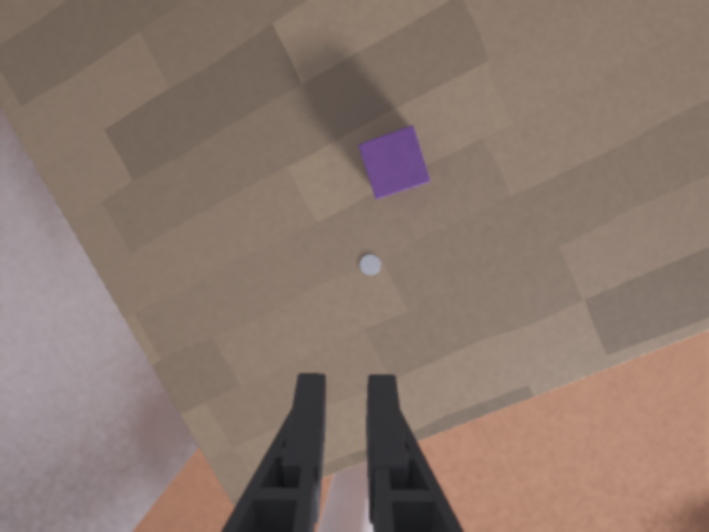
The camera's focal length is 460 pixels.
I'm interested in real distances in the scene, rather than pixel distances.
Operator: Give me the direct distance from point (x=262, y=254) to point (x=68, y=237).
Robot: Looks like 46.3 cm.
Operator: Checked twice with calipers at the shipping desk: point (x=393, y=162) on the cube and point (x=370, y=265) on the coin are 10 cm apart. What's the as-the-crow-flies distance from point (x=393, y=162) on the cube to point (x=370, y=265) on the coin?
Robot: According to the information above, 10 cm.
